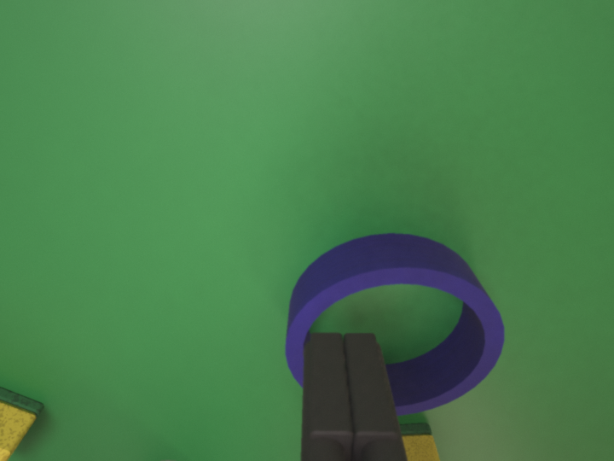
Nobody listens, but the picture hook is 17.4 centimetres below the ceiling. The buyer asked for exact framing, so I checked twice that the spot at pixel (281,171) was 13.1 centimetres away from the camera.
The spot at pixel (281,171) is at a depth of 13.1 centimetres.
